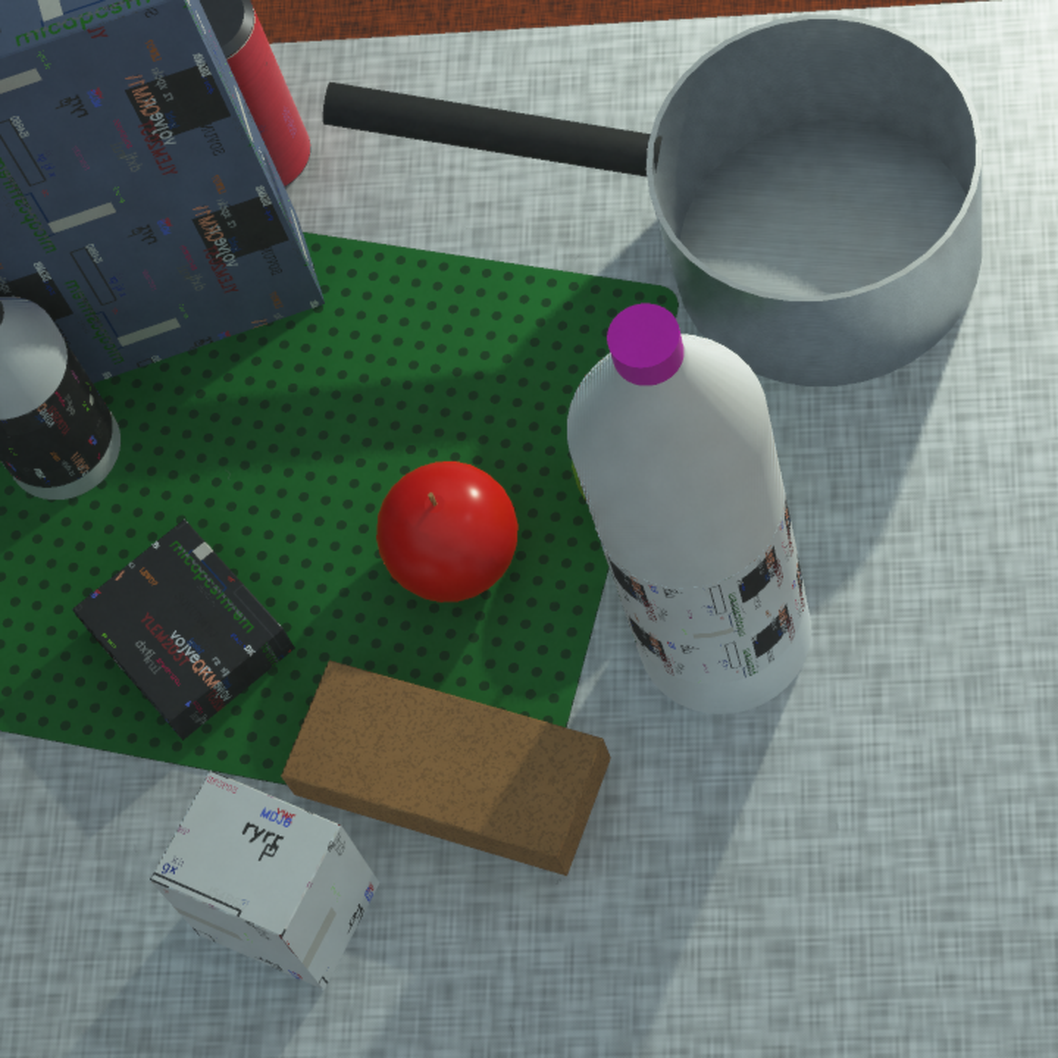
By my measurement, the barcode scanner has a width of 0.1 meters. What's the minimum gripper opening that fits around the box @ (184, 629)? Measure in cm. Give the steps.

Distance from the camera ≈ 149.5 cm
Endpoints: (128, 675), (239, 581)
Apparent size = √((239 − 128)² + (675 − 581)²) = 145 px
Focal length ≈ 2960 px
Physical size = distance from the camera × apparent size / focal length = 149.5 × 145 / 2960 = 7.3 cm
